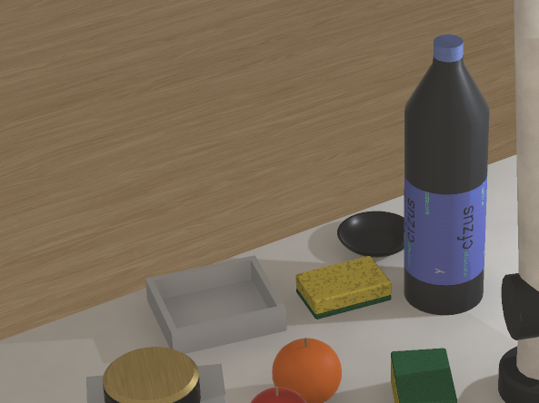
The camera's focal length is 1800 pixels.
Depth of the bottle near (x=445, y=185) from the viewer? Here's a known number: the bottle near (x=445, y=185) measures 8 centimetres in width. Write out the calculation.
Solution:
True span ≈ 8.0 cm (as stated)
Edges: (405, 174), (487, 175)
Apparent span = √((487 − 405)² + (175 − 174)²) = 82 px
Depth = focal length × true span ÷ apparent span = 1800 × 8.0 ÷ 82 = 175.6 cm
